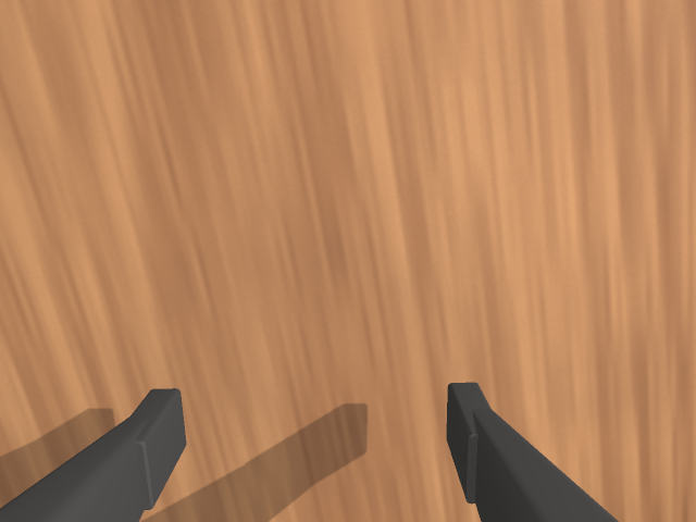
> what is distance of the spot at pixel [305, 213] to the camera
0.136 meters
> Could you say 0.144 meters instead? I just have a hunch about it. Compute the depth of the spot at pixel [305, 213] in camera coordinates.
0.136 meters
